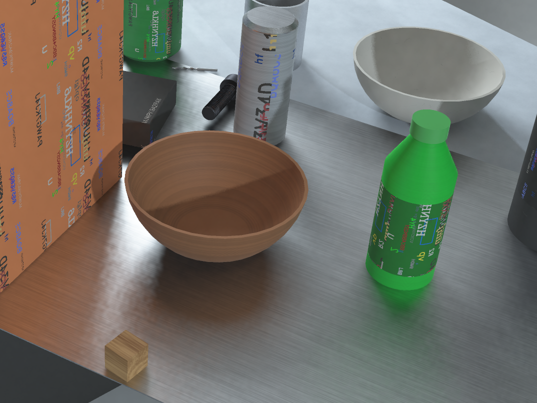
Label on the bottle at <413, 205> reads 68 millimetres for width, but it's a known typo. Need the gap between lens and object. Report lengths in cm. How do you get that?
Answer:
Actual size ~ 5.8 cm
Opposite edges: (378, 192), (450, 206)
Size in pixels = sqrt((450 - 378)**2 + (206 - 192)**2) = 73 px
Focal length ~ 1020 px
Depth = focal length * actual size / size in pixels = 1020 * 5.8 / 73 = 81.0 cm
